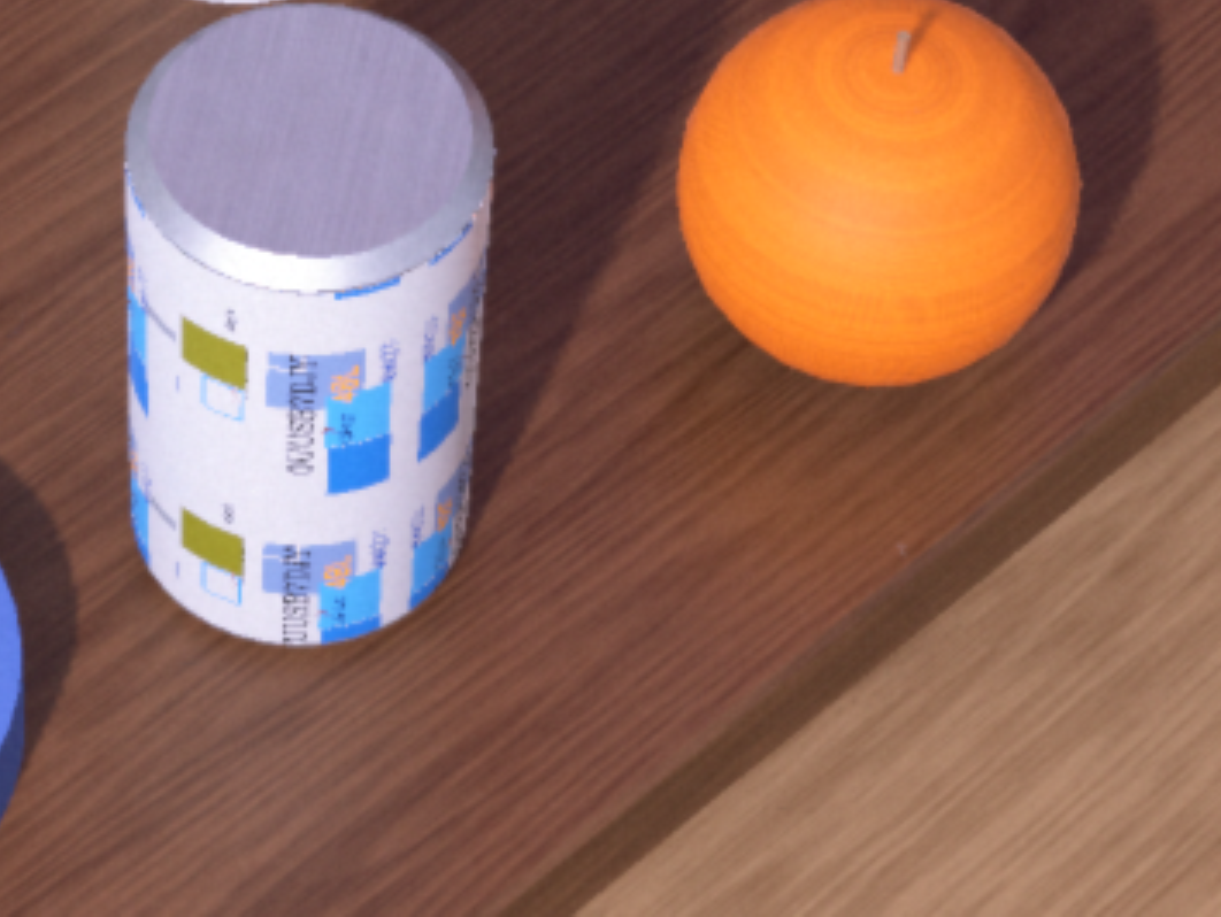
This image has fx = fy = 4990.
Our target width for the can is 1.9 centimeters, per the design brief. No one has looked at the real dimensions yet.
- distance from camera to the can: 88 centimeters
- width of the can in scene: 6.4 centimeters
